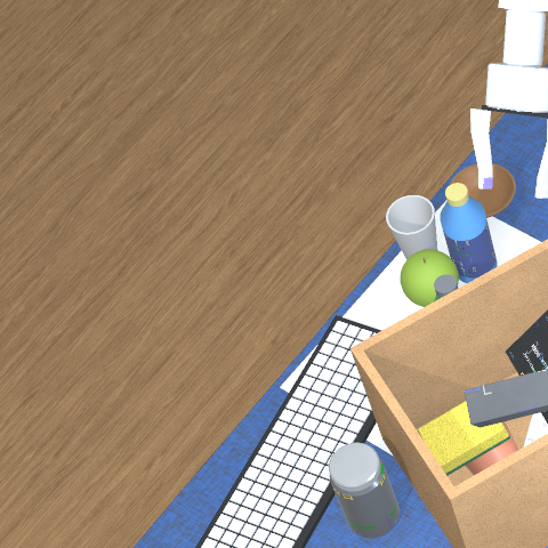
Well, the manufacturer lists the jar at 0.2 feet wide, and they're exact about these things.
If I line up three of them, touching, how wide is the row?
0.6 feet
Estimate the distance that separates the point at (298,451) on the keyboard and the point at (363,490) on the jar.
around 0.6 feet
